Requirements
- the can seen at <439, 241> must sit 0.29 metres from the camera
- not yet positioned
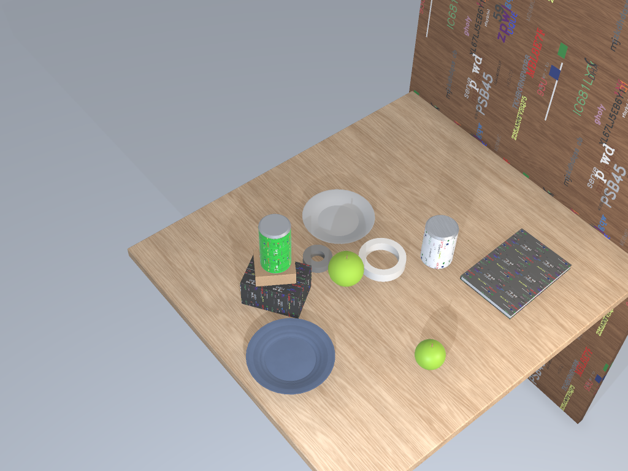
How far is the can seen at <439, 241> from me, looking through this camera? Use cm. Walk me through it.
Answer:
Actual size ~ 7.1 cm
Endpoints: (423, 239), (455, 244)
Size in the image = sqrt((455 - 423)**2 + (244 - 239)**2) = 32 px
Focal length ~ 860 px
Depth = focal length * actual size / size in the image = 860 * 7.1 / 32 = 190.8 cm
